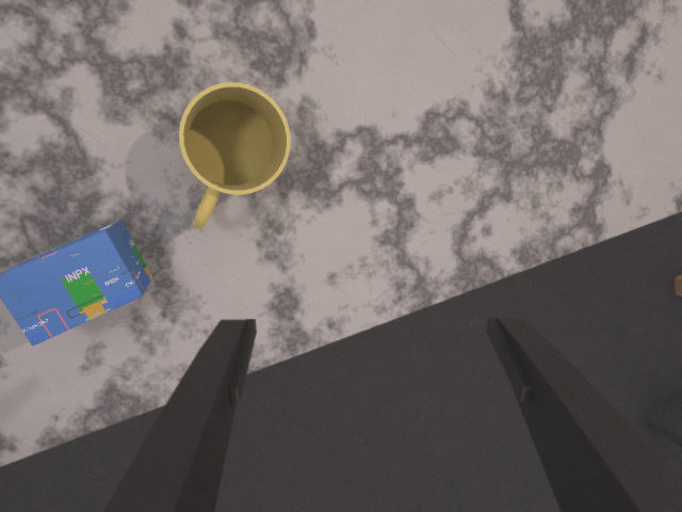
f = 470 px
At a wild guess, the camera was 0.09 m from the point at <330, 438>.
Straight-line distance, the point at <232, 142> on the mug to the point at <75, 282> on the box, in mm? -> approx. 174 millimetres
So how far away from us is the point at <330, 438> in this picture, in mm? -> approx. 1595 millimetres
